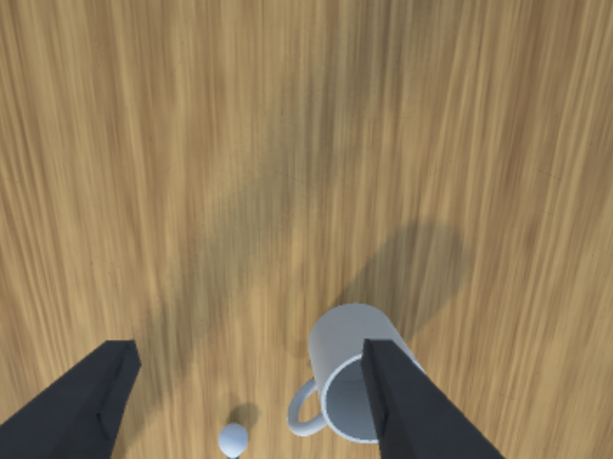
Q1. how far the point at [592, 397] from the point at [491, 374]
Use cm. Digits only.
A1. 11.3

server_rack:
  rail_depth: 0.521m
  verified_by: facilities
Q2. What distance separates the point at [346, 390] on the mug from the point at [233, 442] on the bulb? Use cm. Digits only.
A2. 11

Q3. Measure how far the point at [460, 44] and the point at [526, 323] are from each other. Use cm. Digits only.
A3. 24.6

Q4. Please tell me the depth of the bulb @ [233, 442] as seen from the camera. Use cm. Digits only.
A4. 33.6

